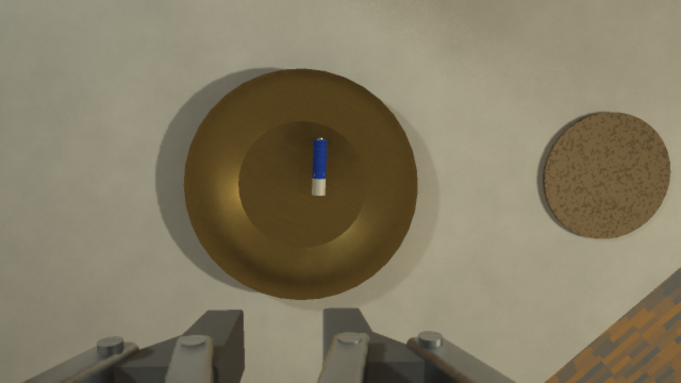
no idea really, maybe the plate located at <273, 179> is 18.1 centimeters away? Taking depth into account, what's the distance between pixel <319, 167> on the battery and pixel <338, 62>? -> 8.4 centimeters
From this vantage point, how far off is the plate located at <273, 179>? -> 39.9 centimeters
